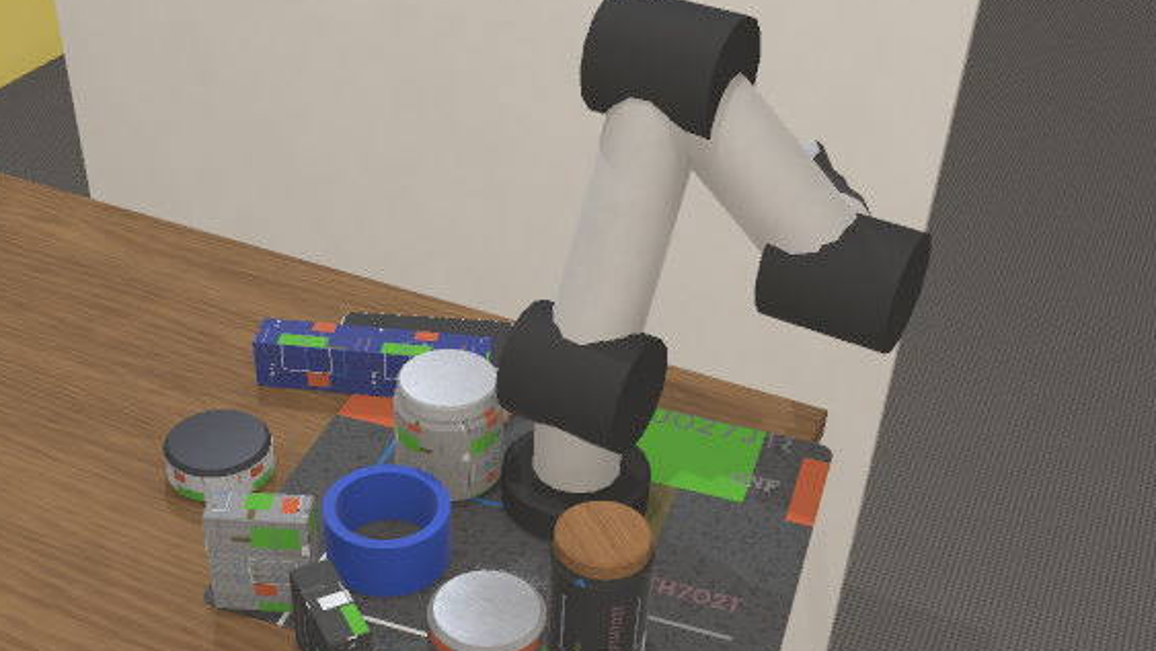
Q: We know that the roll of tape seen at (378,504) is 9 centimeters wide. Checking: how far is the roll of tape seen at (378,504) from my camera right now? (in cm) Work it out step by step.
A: Physical size ≈ 9.0 cm (as stated)
Edge pixels: (325, 530), (450, 530)
Apparent size = 450 − 325 = 125 px
Focal length ≈ 1400 px
Depth = focal length × physical size / apparent size = 1400 × 9.0 / 125 = 100.8 cm
